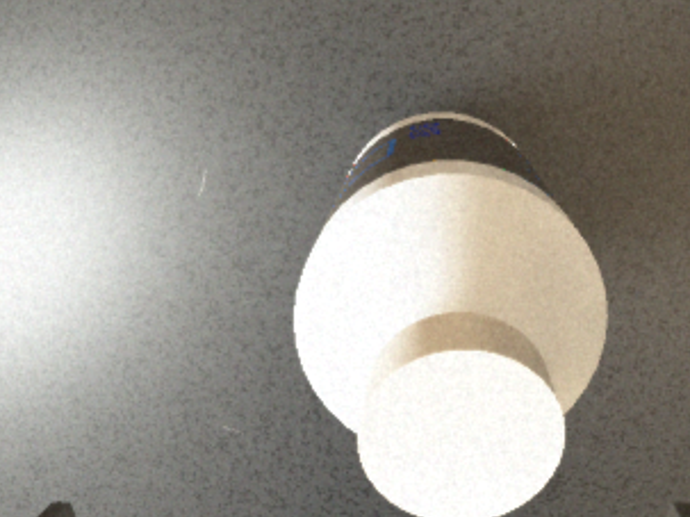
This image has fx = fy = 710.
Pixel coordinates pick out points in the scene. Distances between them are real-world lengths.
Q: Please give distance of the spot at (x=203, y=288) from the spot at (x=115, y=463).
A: about 88 mm
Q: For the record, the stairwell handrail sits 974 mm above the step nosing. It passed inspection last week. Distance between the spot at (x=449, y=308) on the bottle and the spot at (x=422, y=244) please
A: about 13 mm
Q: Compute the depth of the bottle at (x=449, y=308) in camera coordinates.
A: about 108 mm
